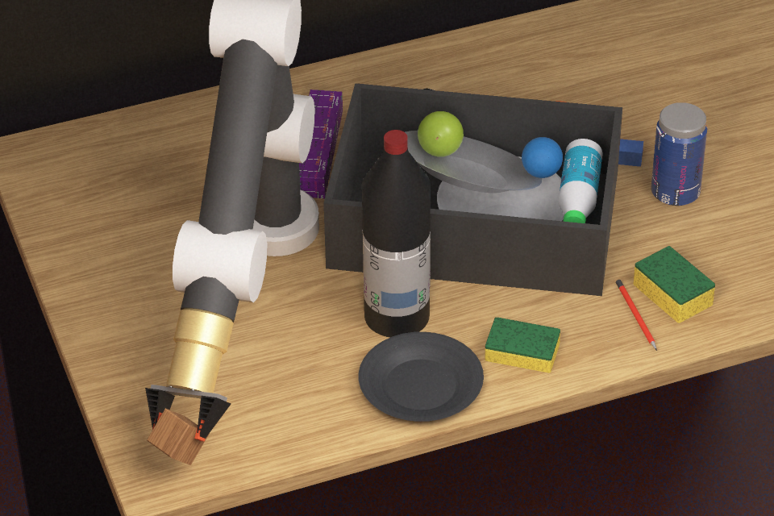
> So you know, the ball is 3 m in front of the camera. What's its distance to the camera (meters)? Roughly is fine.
3 m.
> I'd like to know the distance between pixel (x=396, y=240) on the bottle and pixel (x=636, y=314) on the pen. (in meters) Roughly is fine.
It comes to 0.3 m.
